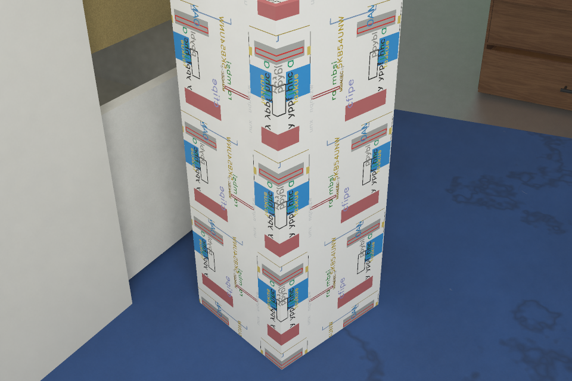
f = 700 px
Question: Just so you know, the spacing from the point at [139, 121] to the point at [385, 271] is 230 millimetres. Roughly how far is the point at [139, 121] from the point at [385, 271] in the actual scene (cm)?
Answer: 23

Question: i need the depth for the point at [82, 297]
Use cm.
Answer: 48.9

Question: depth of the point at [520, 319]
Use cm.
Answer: 52.1

